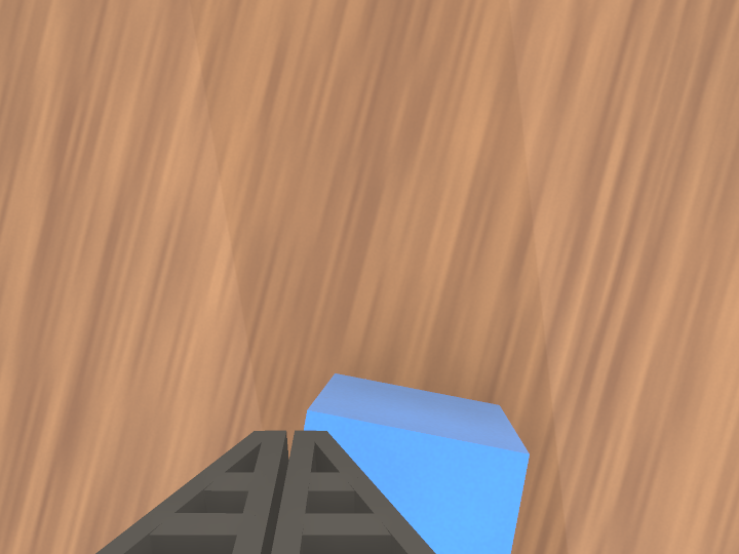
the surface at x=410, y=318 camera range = 16 cm.
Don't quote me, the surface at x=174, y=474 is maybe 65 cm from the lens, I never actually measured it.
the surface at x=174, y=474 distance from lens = 17 cm.
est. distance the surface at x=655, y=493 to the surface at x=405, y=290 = 8 cm.
